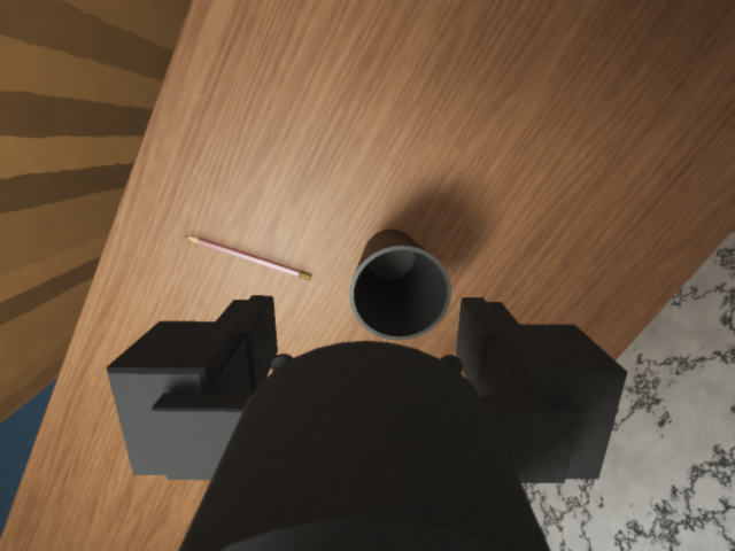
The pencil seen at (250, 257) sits 35.9 centimetres from the camera.
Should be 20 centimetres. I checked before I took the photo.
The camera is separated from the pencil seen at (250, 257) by 20 centimetres.
